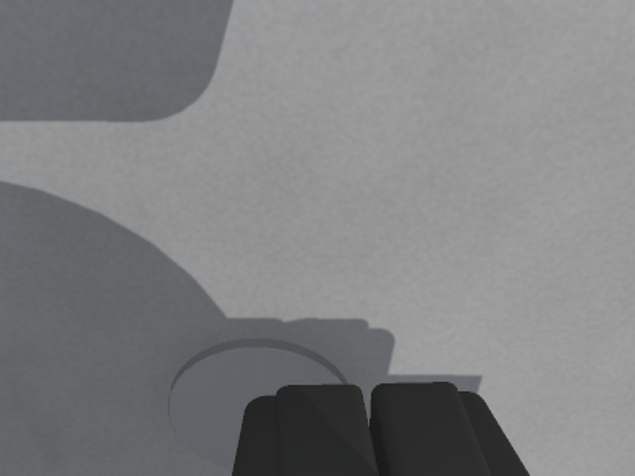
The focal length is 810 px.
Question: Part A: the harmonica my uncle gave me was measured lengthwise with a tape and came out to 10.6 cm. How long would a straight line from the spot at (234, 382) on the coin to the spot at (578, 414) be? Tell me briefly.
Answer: I'd say 4.6 cm.

